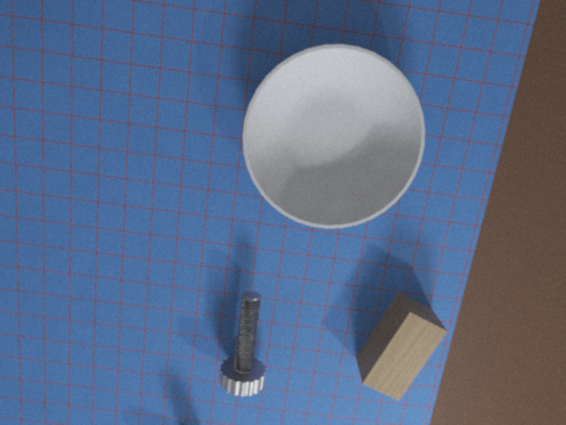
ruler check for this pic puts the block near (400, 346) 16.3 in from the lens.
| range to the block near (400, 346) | 16.3 in. |
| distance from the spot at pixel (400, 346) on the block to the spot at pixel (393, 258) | 3.4 in. |
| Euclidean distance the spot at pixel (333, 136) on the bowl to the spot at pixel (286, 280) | 6.1 in. |
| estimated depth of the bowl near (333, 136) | 15.9 in. |
